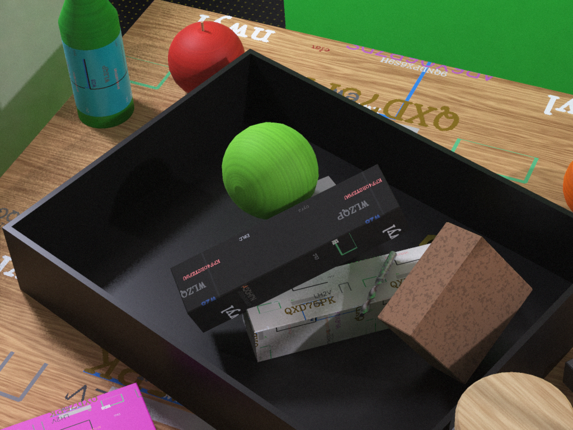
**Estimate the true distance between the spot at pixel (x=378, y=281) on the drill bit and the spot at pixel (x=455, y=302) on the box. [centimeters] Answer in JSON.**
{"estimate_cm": 8.9}

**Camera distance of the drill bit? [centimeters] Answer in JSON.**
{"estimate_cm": 107.1}

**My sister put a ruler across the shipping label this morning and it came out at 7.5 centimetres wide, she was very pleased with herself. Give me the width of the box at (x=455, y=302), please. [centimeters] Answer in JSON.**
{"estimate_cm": 8.6}

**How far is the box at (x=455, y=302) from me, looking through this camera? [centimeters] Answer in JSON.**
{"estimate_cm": 100.1}

